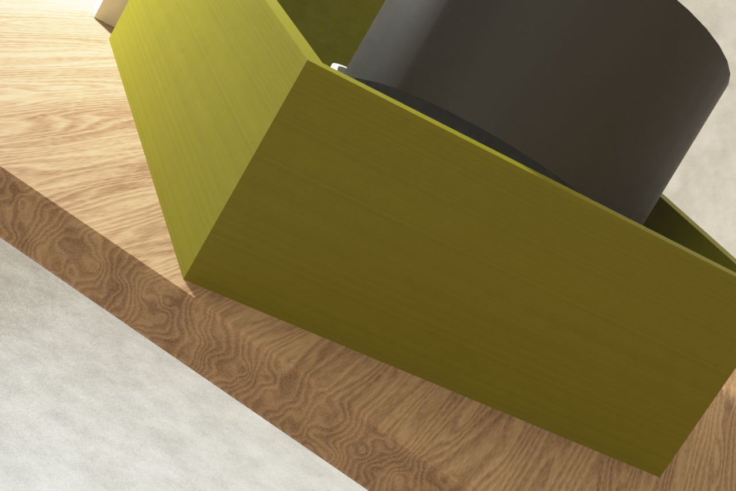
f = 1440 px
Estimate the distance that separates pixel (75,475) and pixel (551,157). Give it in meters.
1.631 m
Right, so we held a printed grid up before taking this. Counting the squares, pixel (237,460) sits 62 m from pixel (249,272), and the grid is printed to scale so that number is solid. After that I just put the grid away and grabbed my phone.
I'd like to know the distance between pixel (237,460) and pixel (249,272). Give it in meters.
That 62 m doesn't fit this picture. I'd estimate 1.933 m.
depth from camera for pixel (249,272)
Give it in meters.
0.688 m
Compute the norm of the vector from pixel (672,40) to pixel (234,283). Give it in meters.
0.271 m
